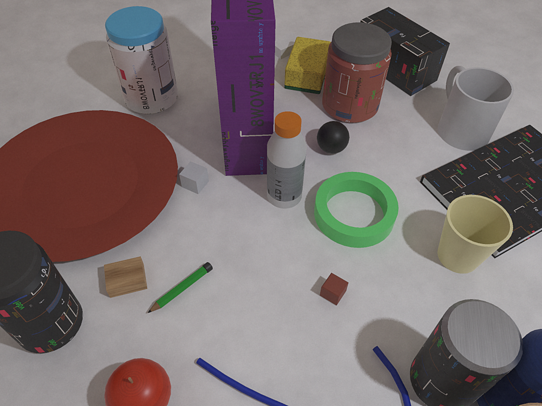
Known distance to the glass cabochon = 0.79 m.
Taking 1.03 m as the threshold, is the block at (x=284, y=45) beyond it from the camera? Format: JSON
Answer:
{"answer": false}
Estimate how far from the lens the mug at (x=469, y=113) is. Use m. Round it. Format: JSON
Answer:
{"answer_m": 0.65}
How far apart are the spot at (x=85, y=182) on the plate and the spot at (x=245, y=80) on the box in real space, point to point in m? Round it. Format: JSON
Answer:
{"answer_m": 0.27}
